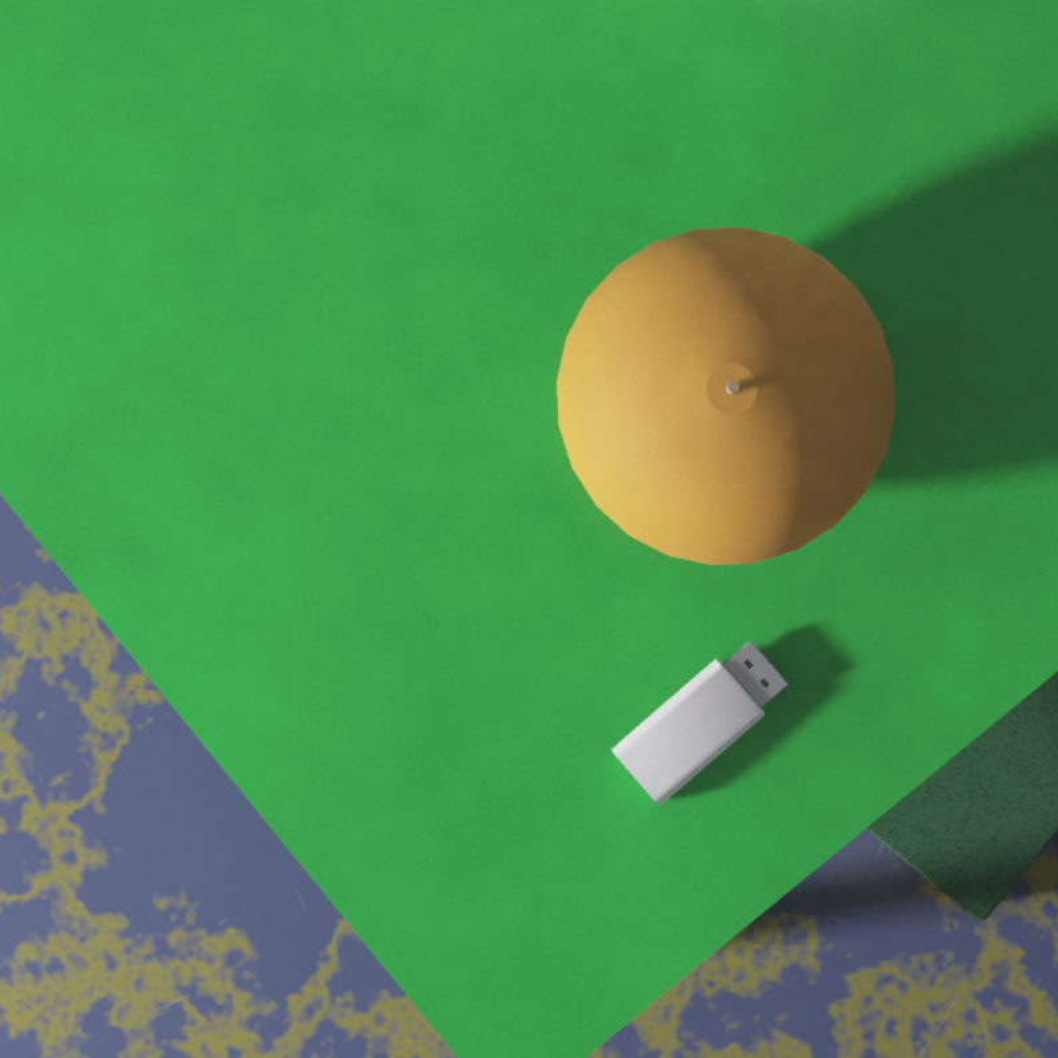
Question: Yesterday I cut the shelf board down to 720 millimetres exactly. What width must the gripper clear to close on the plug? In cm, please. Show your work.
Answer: Depth ≈ 74.9 cm
Opposite edges: (677, 691), (726, 747)
Size in pixels = √((726 − 677)² + (747 − 691)²) = 74 px
Focal length ≈ 3060 px
Real size = depth × size in pixels ÷ focal length = 74.9 × 74 ÷ 3060 = 1.8 cm
